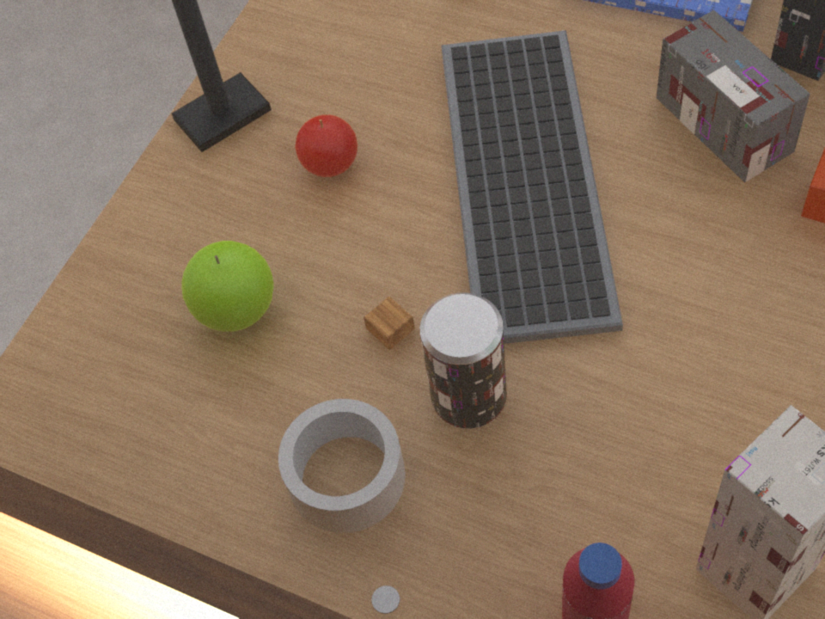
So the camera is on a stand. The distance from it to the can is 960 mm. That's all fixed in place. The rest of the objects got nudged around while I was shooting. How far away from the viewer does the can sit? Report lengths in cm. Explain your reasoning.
Depth = 96.0 cm, as given
Answer: 96.0 cm
